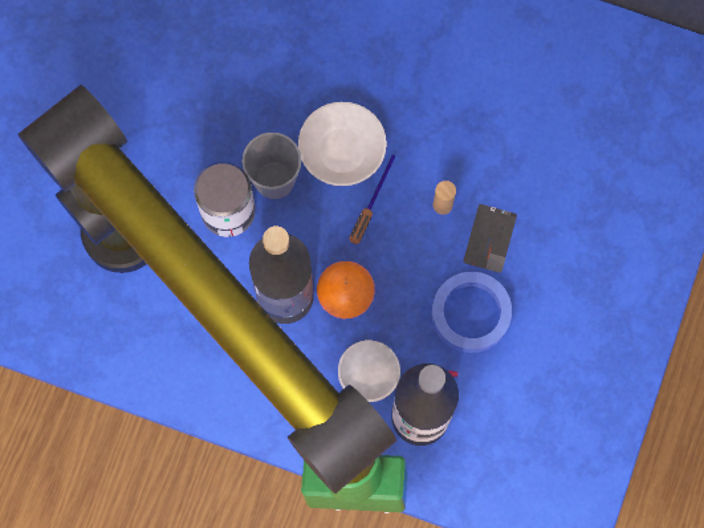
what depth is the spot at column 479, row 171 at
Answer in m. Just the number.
2.2
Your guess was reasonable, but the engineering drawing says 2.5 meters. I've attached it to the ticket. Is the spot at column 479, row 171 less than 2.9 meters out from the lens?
yes
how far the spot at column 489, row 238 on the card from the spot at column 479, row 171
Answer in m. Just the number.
0.11
